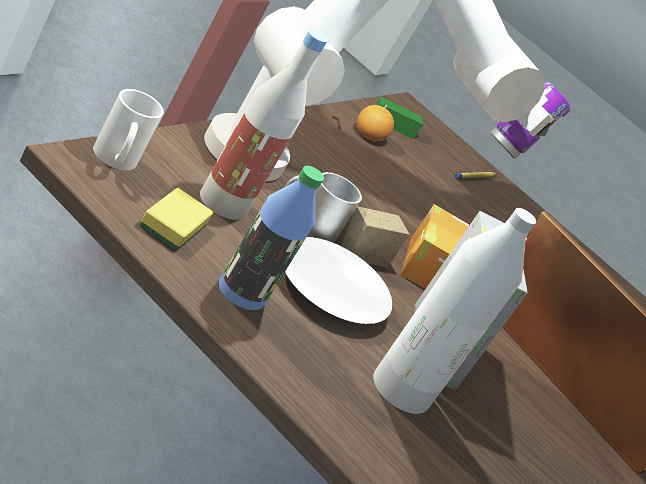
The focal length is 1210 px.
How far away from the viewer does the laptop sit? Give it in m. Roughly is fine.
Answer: 1.7
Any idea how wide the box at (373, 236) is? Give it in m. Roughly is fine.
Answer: 0.1
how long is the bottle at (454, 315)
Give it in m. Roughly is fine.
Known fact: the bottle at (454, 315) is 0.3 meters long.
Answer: 0.3
